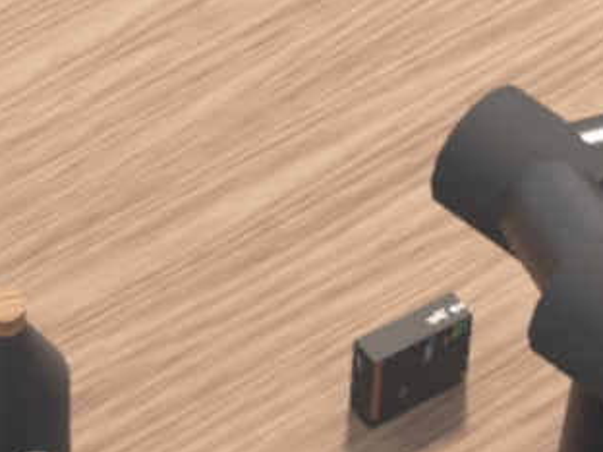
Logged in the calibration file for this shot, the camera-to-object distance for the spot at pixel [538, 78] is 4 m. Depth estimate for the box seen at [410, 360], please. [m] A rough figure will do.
3.7 m

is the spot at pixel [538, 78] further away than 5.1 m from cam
no

